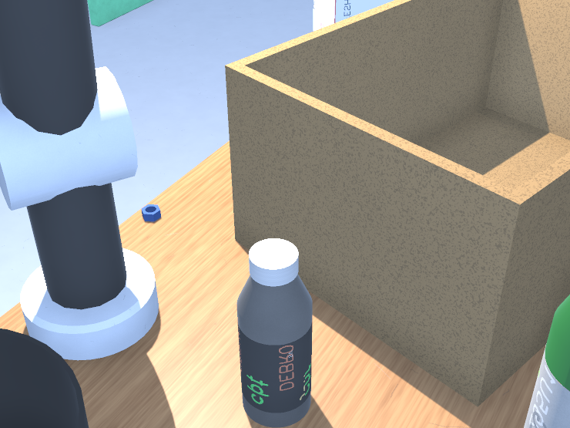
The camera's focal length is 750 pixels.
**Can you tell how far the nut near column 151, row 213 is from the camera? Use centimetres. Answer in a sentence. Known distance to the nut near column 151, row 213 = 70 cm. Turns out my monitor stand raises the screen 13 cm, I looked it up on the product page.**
The depth of the nut near column 151, row 213 is 70 cm.

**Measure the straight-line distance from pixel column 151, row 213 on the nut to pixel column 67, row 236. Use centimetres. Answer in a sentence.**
The direct distance between pixel column 151, row 213 on the nut and pixel column 67, row 236 works out to 18.6 cm.

